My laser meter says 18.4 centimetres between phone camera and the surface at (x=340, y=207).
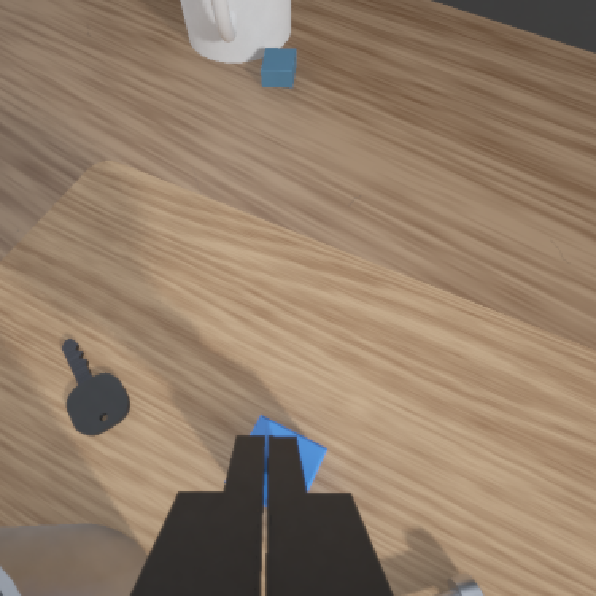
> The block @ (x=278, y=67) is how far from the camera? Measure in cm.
22.1 centimetres
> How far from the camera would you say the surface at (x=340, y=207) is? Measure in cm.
18.4 centimetres
